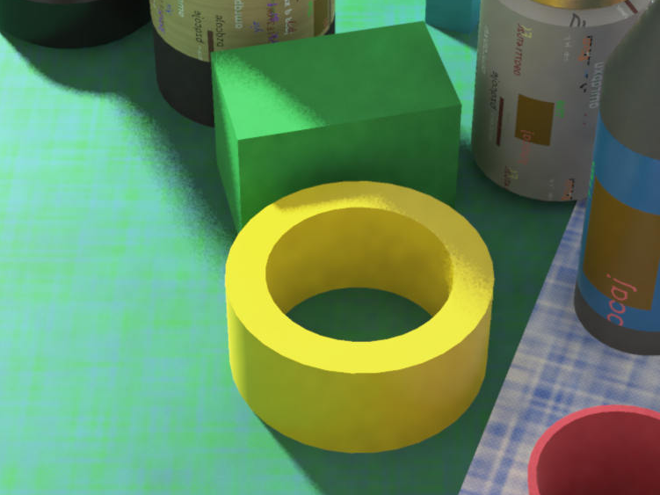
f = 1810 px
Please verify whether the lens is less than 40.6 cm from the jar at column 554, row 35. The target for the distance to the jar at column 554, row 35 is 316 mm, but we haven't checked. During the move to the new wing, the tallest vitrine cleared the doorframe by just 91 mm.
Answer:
no
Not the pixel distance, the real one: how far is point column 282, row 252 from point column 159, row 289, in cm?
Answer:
6.8 cm
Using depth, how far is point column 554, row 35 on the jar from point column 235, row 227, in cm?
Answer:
16.8 cm
